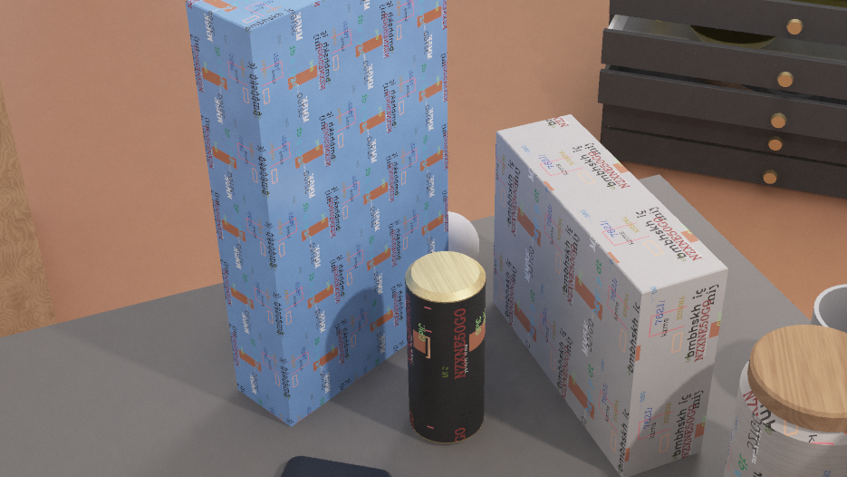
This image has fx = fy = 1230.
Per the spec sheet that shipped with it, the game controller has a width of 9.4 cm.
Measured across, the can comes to 5.1 cm.
